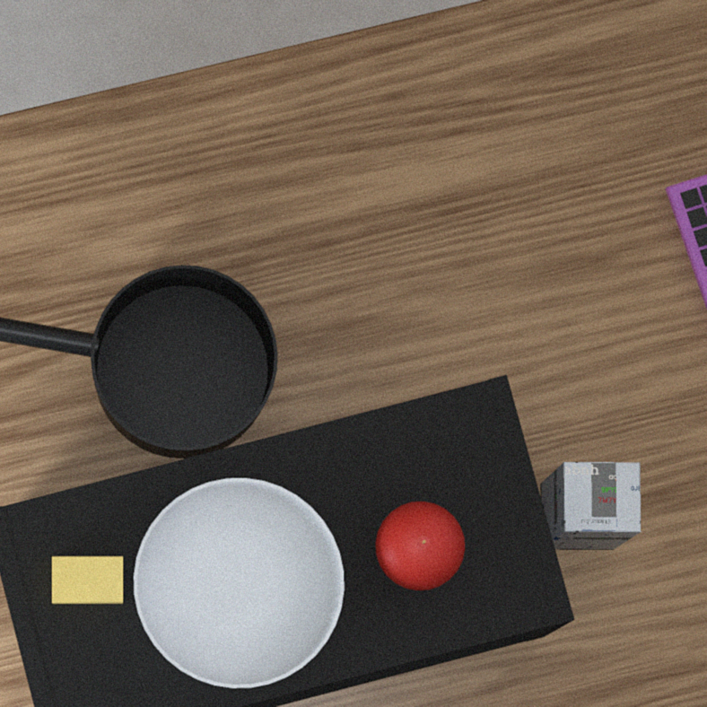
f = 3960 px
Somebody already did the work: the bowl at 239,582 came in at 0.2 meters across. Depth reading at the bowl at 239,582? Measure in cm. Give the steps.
Physical size = 20.0 cm (given)
Opposite edges: (134, 583), (343, 583)
Apparent size = 343 - 134 = 209 px
Depth = focal length * physical size / apparent size = 3960 * 20.0 / 209 = 378.9 cm
